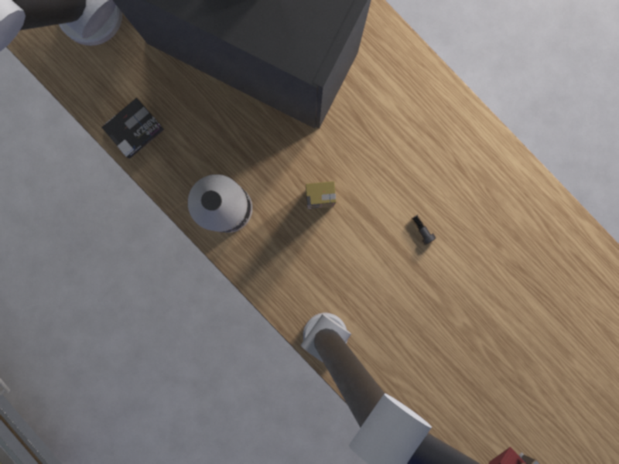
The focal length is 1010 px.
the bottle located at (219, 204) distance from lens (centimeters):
149.4
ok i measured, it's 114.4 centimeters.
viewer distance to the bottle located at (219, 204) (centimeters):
114.4
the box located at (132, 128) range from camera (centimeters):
136.2
